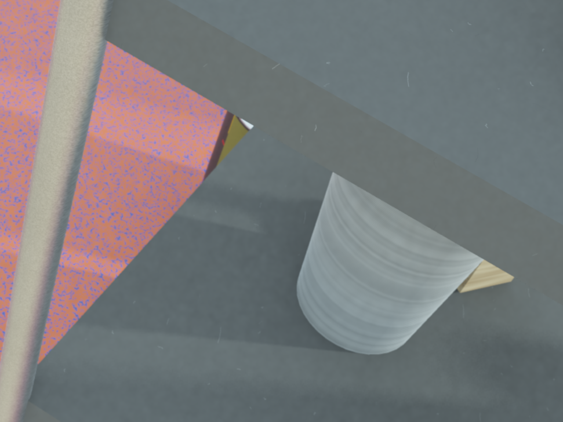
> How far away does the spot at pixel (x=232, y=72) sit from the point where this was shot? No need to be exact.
It's roughly 8 in from the lens.
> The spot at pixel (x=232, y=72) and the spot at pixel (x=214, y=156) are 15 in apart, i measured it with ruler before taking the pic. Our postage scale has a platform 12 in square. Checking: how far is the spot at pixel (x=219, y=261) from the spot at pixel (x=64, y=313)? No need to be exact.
I get 8 in.
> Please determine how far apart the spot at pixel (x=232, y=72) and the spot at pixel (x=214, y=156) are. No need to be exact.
From what you told me, 15 in.
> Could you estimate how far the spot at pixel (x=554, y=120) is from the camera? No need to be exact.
It's 8 in away.
